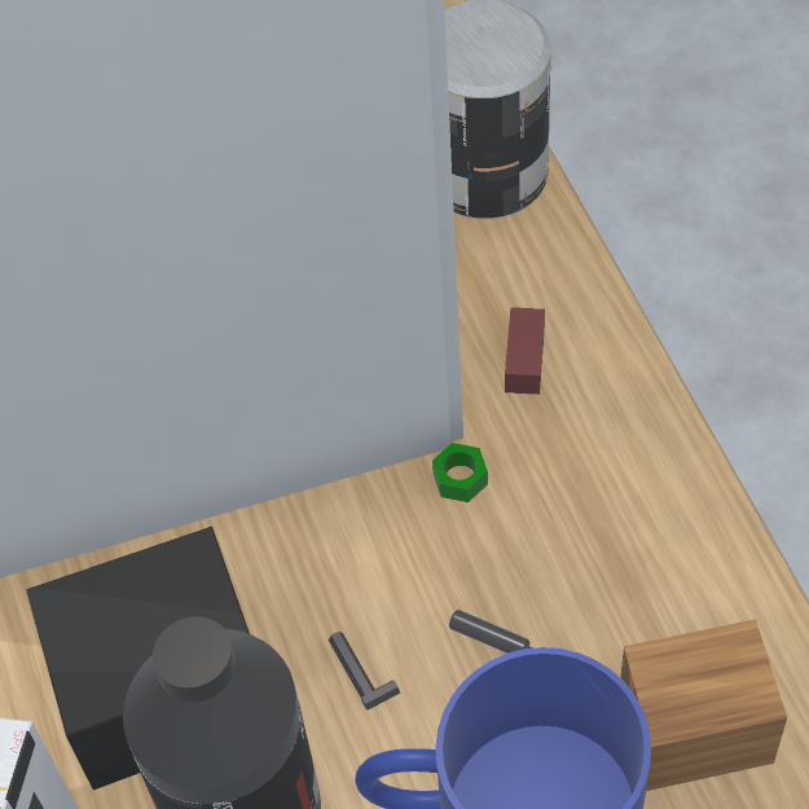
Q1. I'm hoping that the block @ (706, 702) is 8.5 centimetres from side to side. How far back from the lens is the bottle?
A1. 70.3 centimetres.

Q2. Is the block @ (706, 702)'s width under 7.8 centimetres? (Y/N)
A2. Y.

